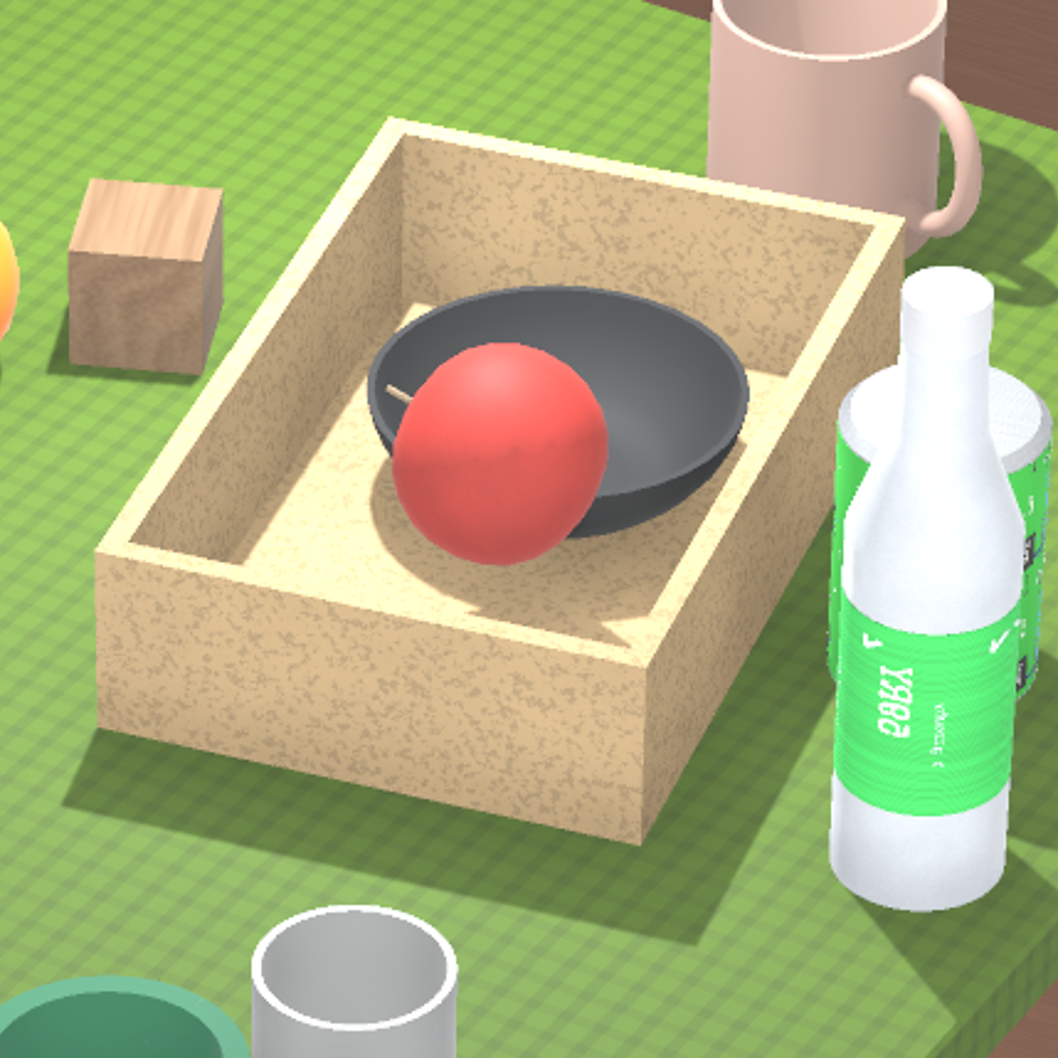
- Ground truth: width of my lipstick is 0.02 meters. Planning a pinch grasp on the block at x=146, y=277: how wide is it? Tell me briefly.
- My estimate is 0.06 meters.
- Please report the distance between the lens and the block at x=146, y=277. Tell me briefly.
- Close to 3.13 meters.
